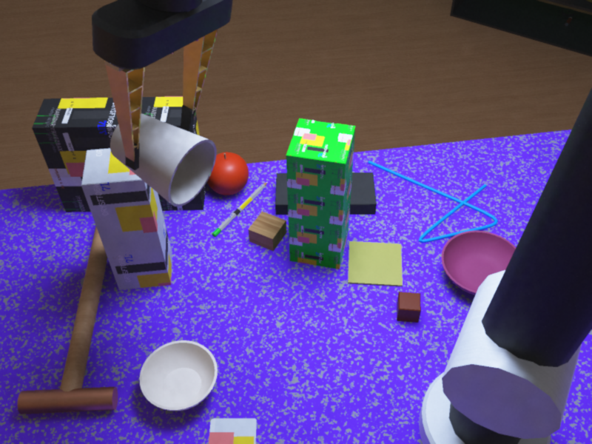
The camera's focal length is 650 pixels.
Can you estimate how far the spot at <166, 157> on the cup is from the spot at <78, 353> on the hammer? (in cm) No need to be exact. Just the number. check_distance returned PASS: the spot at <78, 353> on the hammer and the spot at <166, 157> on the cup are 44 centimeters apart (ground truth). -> 44
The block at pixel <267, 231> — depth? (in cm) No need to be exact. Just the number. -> 130
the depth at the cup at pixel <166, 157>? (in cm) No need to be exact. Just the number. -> 88
